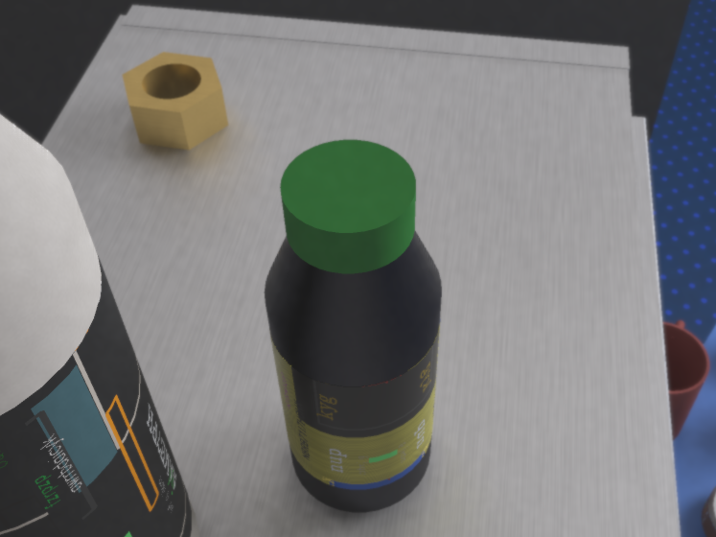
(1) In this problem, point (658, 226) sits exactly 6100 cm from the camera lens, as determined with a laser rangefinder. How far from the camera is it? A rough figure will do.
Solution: I think there's been a mix-up: it looks like 232 cm, not 6100 cm.
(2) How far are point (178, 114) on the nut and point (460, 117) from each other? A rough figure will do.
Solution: 12 cm
